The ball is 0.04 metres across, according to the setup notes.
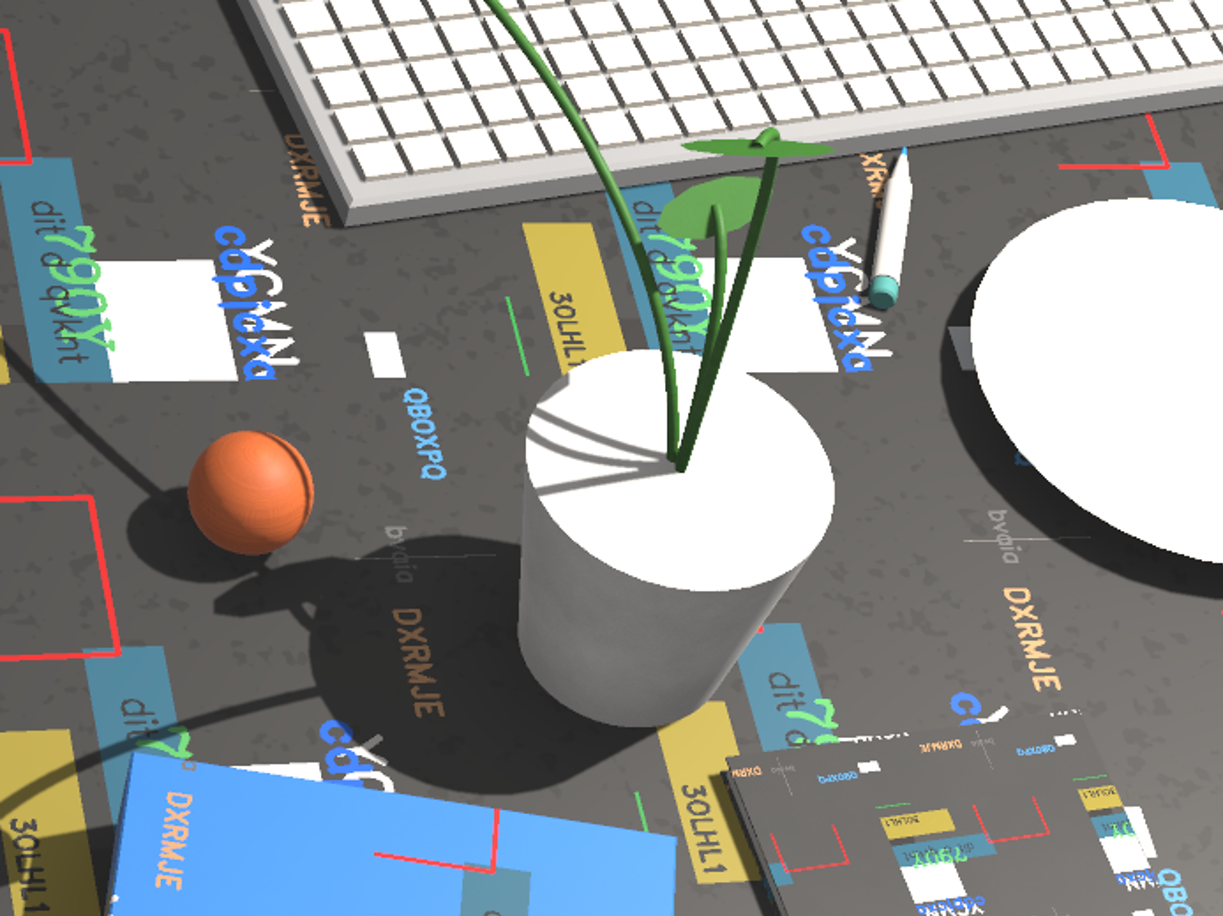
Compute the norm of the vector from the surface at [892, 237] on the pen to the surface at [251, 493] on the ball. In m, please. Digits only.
0.3
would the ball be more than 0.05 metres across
nope
